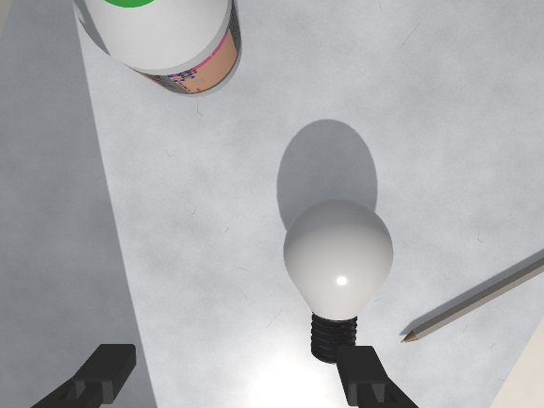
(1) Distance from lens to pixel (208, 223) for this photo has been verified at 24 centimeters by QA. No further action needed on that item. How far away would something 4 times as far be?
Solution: 96 centimeters.
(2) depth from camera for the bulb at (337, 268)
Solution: 18.4 centimeters.
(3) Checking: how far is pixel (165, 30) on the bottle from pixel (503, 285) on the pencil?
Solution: 24 centimeters.
